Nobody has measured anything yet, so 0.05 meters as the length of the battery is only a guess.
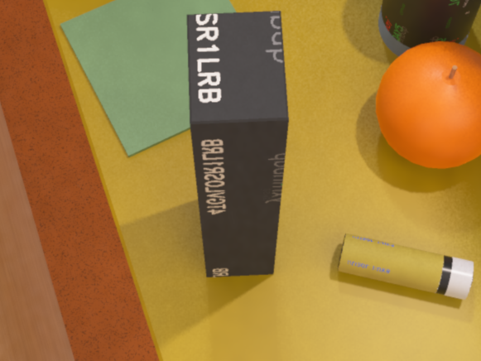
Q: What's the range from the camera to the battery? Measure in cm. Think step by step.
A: Real size ≈ 7.0 cm
Edges: (341, 252), (472, 281)
Size in pixels = √((472 - 341)² + (281 - 252)²) = 134 px
Focal length ≈ 990 px
Depth = focal length · real size / size in pixels = 990 · 7.0 / 134 = 51.7 cm
